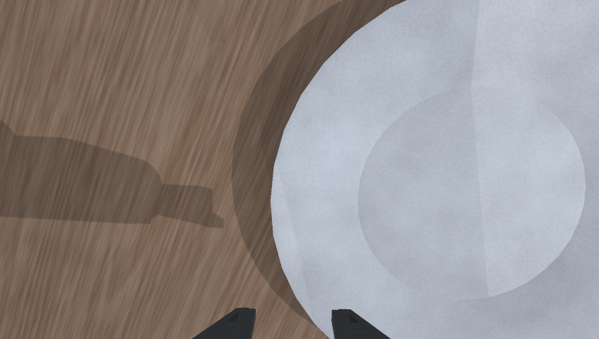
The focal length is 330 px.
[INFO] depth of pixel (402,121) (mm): 145
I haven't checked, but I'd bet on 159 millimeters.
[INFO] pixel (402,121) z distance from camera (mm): 145
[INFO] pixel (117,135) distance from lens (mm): 158
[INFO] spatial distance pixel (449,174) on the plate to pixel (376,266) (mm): 55
